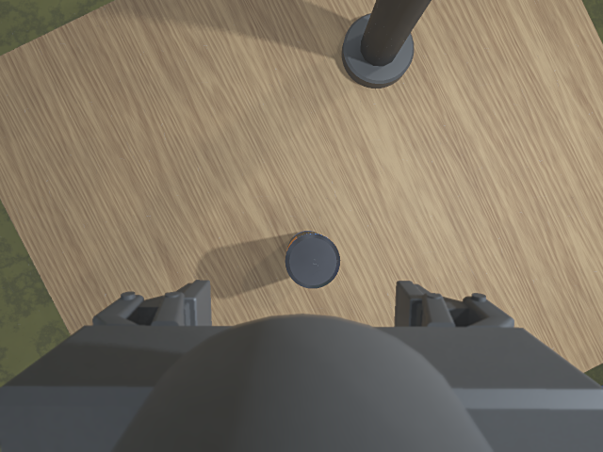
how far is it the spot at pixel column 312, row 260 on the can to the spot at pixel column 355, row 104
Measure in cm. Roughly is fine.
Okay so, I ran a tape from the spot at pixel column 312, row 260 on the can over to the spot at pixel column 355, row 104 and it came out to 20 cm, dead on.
20 cm
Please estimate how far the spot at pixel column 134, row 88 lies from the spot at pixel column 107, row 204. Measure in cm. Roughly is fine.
13 cm
